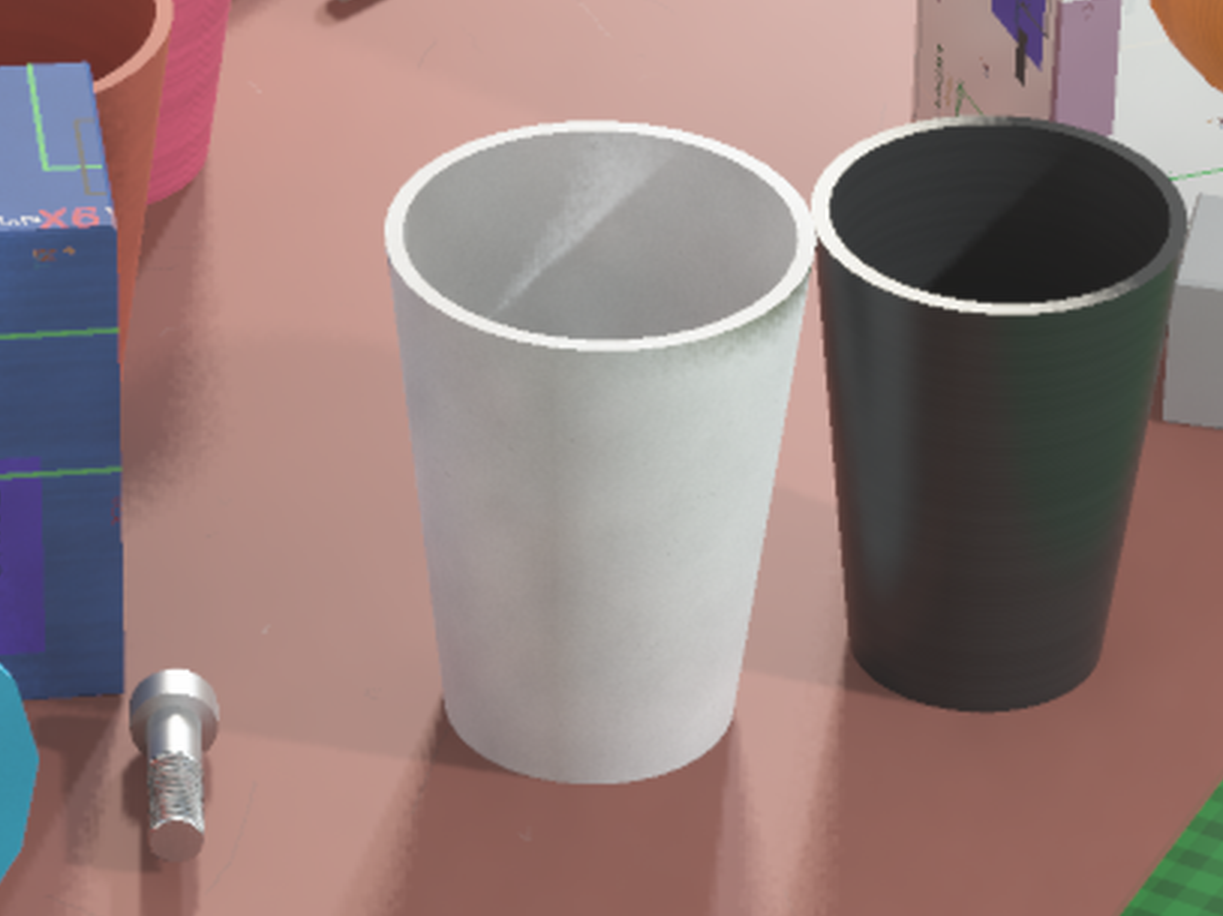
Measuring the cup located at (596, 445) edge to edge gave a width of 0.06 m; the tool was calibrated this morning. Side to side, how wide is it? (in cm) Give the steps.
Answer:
Actual span ≈ 6.0 cm (your figure)
Answer: 6.0 cm
